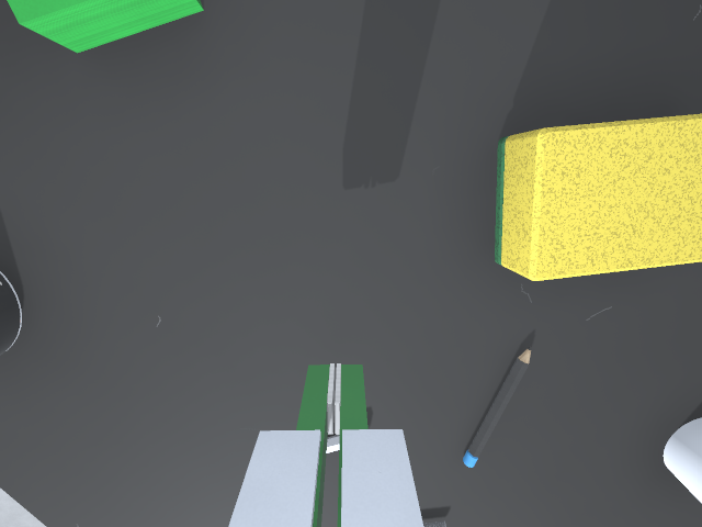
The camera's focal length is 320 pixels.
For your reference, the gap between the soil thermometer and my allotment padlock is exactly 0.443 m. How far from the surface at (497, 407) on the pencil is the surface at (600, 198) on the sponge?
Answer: 0.134 m
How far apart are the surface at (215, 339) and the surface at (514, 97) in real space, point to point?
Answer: 0.202 m
